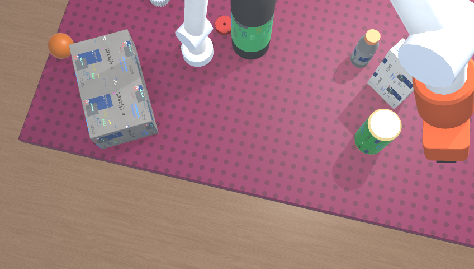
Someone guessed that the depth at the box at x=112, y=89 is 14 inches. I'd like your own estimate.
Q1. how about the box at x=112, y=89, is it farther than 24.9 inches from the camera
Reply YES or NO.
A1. YES

